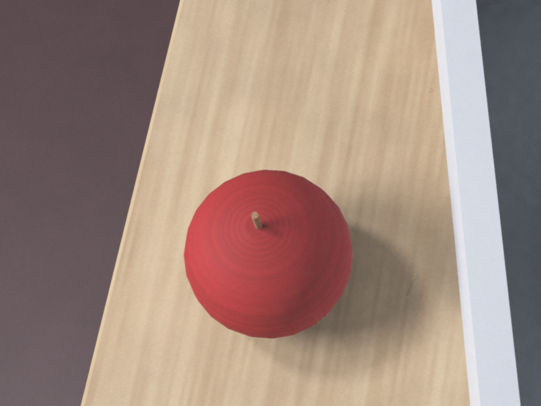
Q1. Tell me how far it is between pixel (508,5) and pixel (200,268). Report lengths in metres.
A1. about 0.178 meters

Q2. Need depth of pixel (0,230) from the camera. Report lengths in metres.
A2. about 1.402 meters

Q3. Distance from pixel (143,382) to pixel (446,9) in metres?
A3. about 0.18 meters

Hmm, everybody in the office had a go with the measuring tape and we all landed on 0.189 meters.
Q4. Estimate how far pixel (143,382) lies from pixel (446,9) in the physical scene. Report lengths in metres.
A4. 0.189 meters

